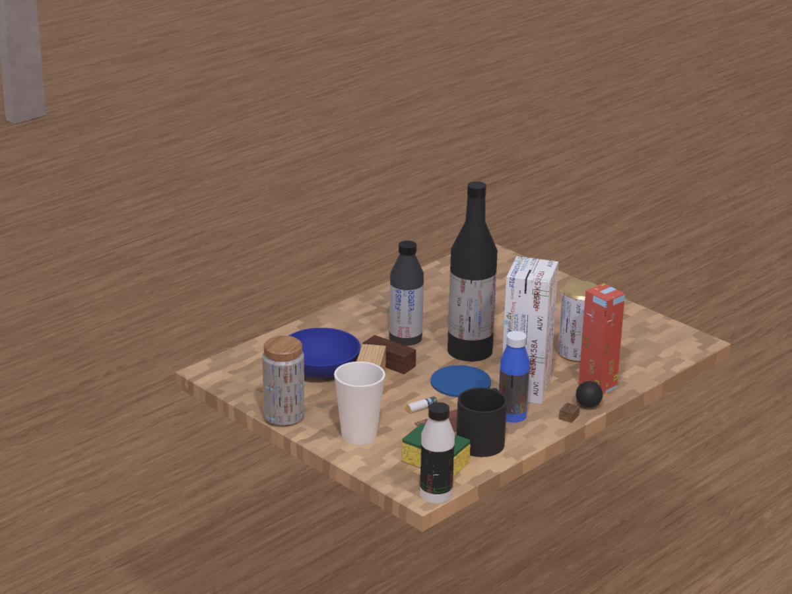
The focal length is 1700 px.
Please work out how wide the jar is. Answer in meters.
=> Approximately 0.06 meters
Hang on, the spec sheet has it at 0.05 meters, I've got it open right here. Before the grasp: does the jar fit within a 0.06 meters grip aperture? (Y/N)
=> Y
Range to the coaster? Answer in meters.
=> Approximately 2.21 meters
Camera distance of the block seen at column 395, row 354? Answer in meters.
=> Approximately 2.23 meters
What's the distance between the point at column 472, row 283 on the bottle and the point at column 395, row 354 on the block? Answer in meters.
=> Approximately 0.14 meters
